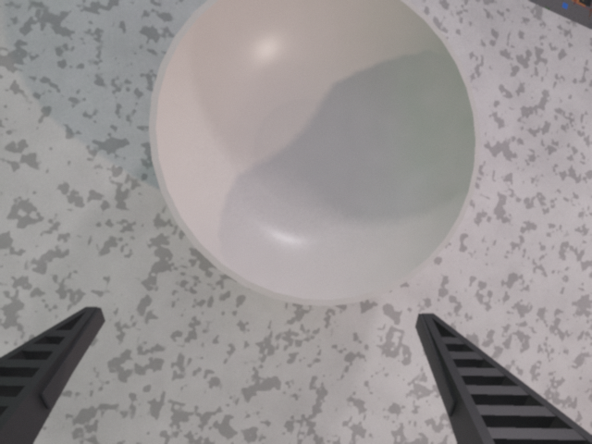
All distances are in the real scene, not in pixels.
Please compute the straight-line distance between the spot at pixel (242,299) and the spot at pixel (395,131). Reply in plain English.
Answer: Straight-line distance, the spot at pixel (242,299) to the spot at pixel (395,131): 5.4 inches.
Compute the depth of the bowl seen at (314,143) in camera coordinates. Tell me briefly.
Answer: The depth of the bowl seen at (314,143) is 8.8 inches.
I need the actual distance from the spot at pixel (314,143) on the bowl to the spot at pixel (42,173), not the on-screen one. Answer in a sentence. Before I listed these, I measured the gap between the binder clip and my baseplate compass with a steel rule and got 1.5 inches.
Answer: The Euclidean distance from the spot at pixel (314,143) on the bowl to the spot at pixel (42,173) measures 6 inches.
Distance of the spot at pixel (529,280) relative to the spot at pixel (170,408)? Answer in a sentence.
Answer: A string stretched from the spot at pixel (170,408) to the spot at pixel (529,280) would measure 9.7 inches.
